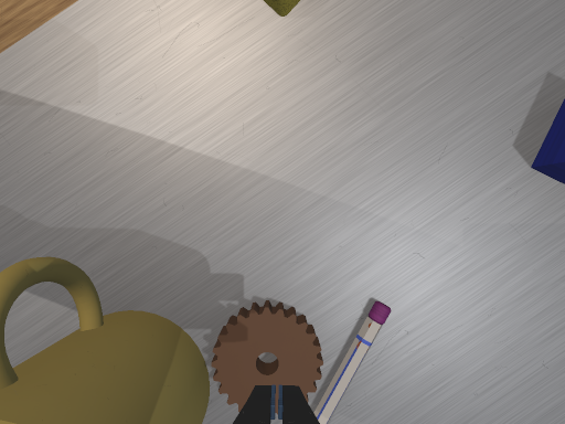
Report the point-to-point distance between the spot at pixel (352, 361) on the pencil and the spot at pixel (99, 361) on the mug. 0.118 m.
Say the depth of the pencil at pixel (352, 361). 0.192 m.
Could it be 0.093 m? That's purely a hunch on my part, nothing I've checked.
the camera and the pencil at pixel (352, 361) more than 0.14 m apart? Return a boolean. True
